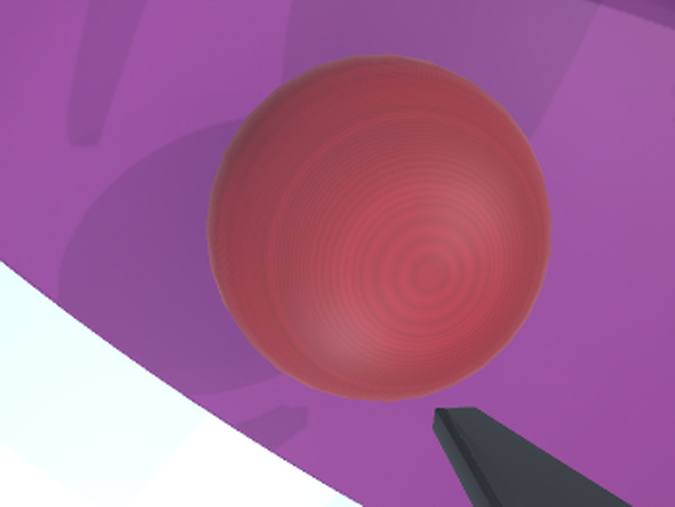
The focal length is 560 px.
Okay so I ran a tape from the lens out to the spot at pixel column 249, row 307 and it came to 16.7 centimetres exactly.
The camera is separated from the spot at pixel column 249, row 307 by 16.7 centimetres.
